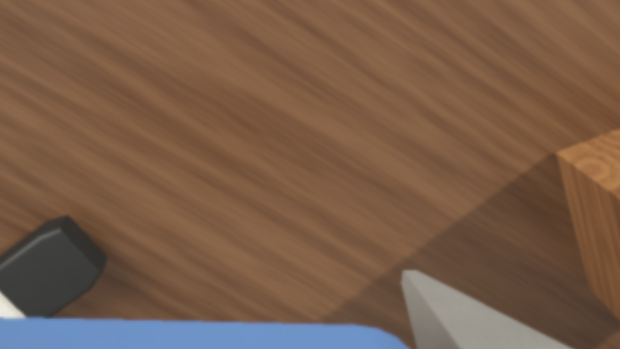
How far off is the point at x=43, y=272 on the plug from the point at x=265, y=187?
7 centimeters.
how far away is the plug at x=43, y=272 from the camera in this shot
18.9 centimeters.
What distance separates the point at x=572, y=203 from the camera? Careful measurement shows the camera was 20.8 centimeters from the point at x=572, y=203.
20.8 centimeters.
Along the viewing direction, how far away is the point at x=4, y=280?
18.8 centimeters.
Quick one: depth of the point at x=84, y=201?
19.5 centimeters.
